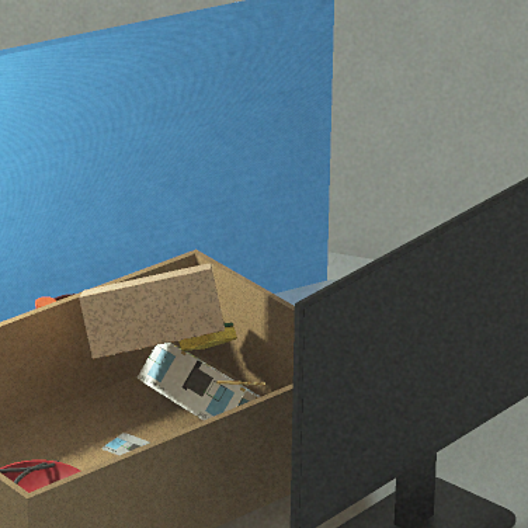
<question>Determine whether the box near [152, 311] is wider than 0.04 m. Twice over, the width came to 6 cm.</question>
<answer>Yep.</answer>
